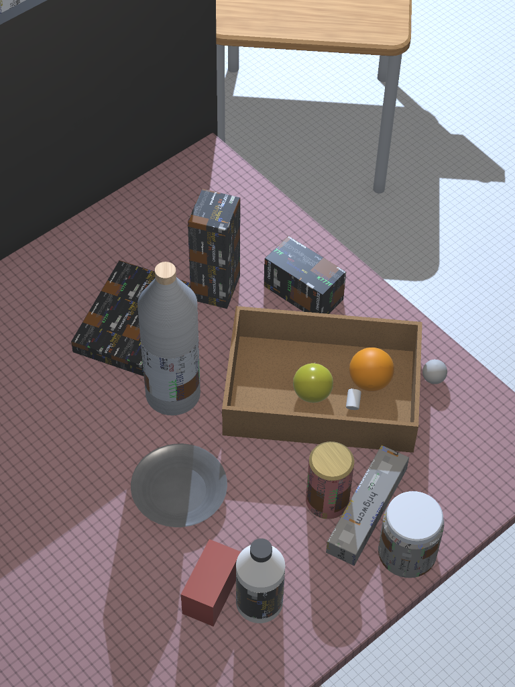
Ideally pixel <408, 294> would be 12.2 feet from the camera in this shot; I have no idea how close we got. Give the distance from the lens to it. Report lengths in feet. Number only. 10.3
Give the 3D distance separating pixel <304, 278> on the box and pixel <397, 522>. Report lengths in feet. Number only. 1.6
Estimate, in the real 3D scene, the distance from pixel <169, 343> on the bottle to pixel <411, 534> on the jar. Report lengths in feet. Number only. 1.5
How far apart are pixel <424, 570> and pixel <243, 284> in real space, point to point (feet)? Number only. 2
